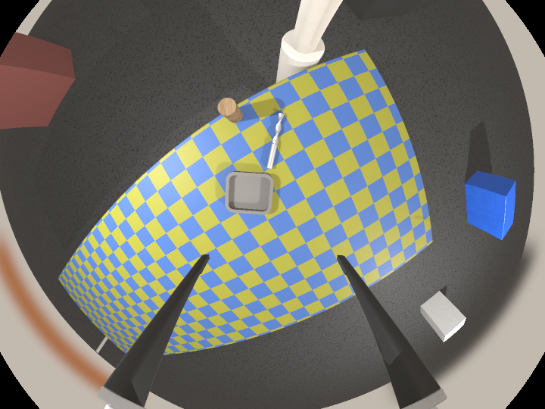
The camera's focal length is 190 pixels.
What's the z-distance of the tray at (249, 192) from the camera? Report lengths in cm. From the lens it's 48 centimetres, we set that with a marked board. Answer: 48 centimetres
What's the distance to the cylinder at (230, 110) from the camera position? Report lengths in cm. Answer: 33.6 centimetres
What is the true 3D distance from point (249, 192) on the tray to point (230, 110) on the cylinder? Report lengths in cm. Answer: 21.1 centimetres
